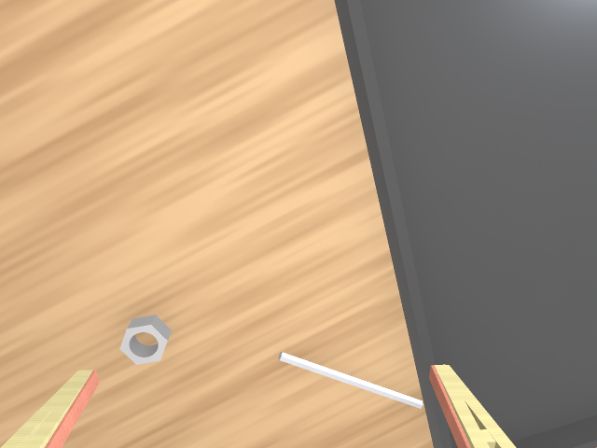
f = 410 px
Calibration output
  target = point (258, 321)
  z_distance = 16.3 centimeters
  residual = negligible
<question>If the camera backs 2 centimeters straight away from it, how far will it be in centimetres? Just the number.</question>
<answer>18.3</answer>
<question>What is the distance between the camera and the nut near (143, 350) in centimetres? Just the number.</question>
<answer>15.7</answer>
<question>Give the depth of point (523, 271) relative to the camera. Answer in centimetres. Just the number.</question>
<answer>16.6</answer>
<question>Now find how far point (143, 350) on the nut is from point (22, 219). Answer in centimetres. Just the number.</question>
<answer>6.3</answer>
